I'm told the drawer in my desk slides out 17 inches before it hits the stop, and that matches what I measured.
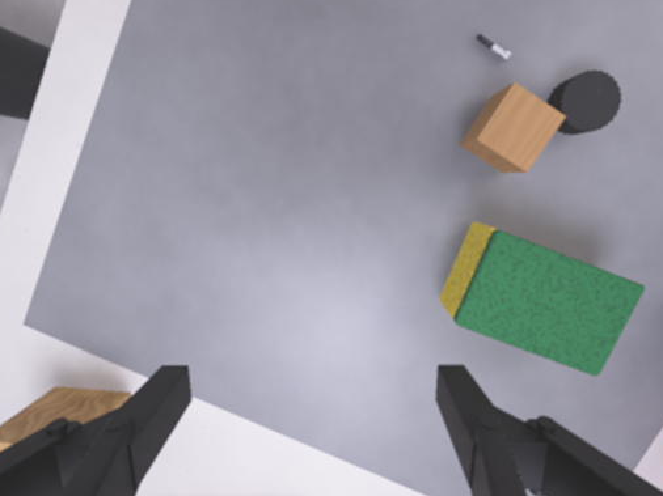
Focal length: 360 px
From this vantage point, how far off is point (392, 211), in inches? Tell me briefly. 8.8 inches, roughly.
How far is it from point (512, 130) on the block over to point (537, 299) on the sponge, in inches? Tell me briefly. It comes to 3.5 inches.
